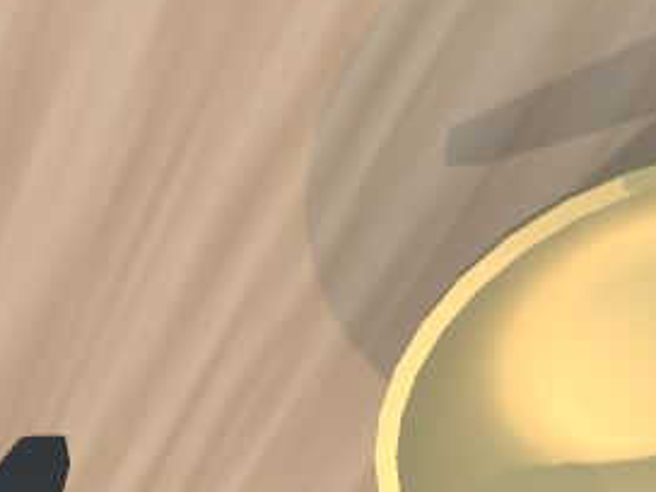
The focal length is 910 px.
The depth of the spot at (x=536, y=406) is 6 inches.
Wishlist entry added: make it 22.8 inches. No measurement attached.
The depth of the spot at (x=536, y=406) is 6 inches.
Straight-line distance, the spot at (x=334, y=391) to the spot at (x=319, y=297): 0.8 inches.
